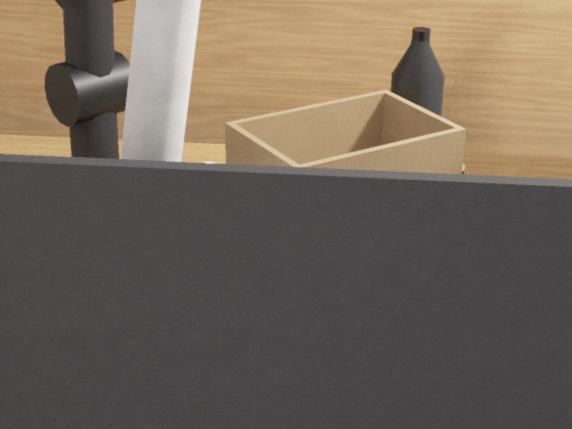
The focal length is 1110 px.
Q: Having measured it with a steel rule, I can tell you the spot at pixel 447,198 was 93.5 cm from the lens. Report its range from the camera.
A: 93.5 cm.
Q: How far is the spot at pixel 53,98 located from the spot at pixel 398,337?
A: ~69.5 cm.
